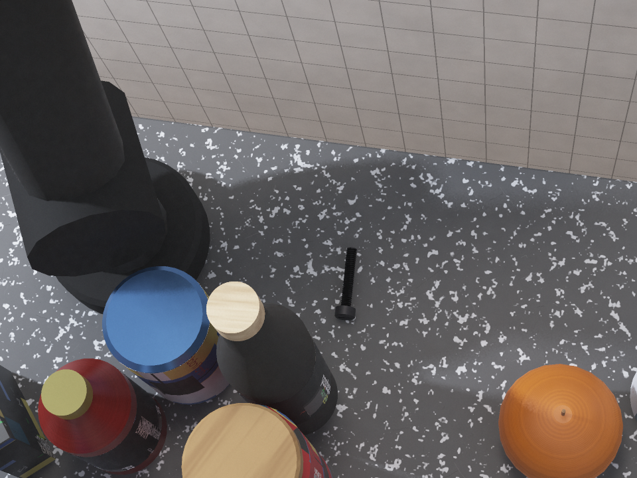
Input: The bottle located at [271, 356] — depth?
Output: 712 mm
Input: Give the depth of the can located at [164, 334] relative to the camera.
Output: 792 mm
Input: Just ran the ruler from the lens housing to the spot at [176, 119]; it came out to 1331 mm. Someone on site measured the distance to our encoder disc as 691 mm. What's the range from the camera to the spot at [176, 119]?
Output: 1331 mm
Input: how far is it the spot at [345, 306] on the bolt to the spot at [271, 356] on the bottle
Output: 176 mm
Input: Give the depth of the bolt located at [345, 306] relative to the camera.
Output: 880 mm
